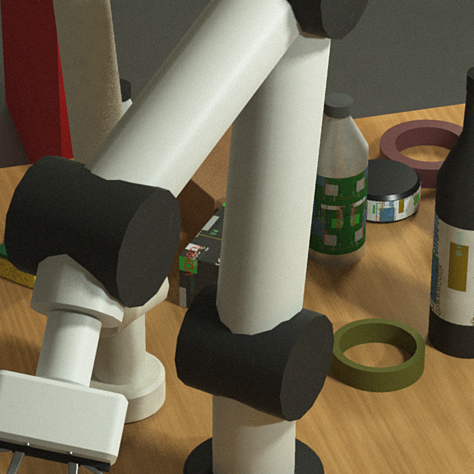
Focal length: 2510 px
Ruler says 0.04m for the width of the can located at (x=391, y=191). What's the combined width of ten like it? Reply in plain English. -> It works out to 0.4m.
